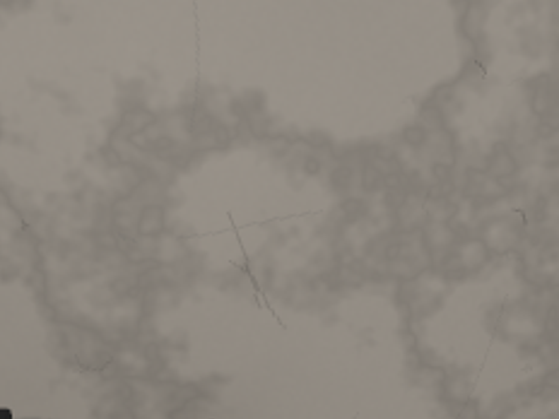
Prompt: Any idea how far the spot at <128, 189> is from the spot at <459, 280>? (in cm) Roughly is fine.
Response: 4 centimeters

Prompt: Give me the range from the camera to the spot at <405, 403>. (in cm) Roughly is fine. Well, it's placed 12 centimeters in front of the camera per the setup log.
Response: 12 centimeters

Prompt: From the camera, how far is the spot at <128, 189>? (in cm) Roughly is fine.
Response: 11 centimeters

